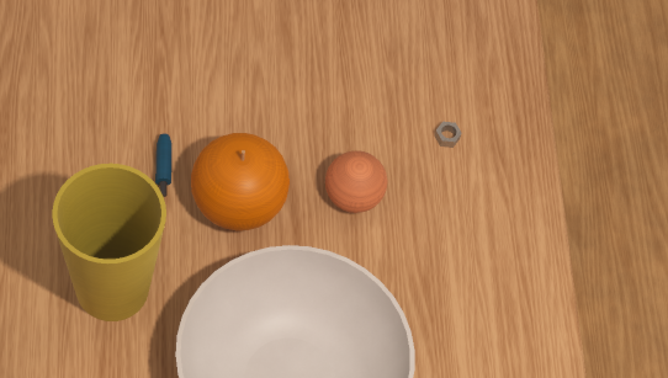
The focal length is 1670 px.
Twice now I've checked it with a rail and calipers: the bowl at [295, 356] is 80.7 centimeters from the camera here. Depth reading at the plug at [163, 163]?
84.5 centimeters
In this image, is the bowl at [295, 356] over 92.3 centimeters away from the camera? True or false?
false
